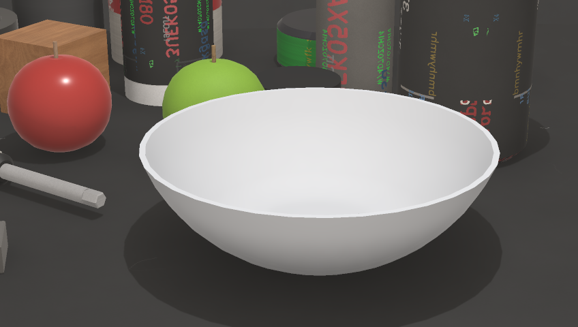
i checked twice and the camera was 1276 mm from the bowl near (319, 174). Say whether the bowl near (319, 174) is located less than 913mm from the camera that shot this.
no
